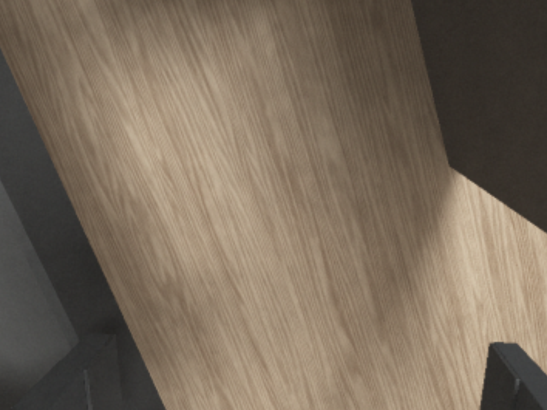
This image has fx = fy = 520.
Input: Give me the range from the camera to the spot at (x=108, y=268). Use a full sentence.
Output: Seen from the camera, the spot at (x=108, y=268) lies at a depth of 979 millimeters.
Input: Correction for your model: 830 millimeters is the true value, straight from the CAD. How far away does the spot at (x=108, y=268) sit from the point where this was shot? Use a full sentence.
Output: Relative to the camera, the spot at (x=108, y=268) sits at a depth of 830 millimeters.
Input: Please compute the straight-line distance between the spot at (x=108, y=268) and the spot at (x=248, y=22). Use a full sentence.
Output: The Euclidean distance from the spot at (x=108, y=268) to the spot at (x=248, y=22) measures 421 millimeters.
